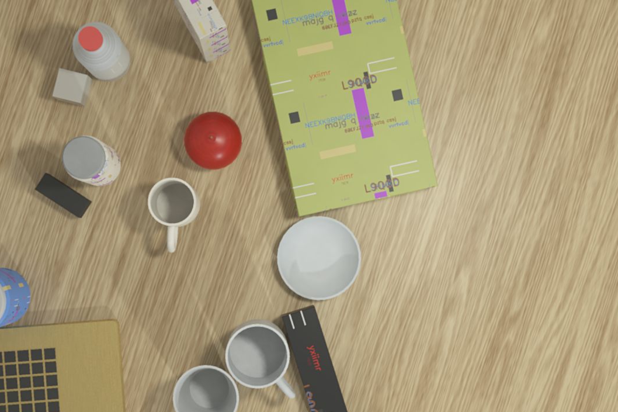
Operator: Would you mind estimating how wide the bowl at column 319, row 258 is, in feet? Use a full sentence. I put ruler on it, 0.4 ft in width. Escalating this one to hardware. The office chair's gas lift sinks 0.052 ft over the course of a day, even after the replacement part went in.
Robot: In reality, the bowl at column 319, row 258 is 0.4 ft wide.
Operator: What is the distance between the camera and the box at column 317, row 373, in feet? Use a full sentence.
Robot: The distance from the camera to the box at column 317, row 373 is 4.9 ft.
